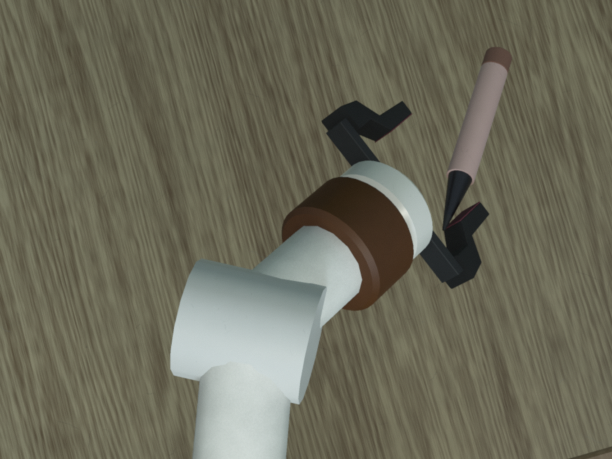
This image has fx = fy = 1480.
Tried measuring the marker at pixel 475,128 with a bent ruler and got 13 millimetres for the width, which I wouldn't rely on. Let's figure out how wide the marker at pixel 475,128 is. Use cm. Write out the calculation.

Distance from the camera ≈ 94.9 cm
Edge pixels: (459, 135), (485, 143)
Apparent size = sqrt((485 - 459)^2 + (143 - 135)^2) = 27 px
Physical size = distance from the camera * apparent size / focal length = 94.9 * 27 / 1480 = 1.7 cm
